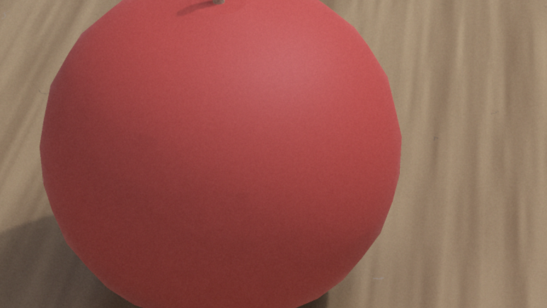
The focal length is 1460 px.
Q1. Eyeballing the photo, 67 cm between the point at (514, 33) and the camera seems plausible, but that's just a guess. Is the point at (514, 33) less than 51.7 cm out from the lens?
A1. yes

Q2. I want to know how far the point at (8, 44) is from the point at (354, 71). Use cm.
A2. 16.6 cm

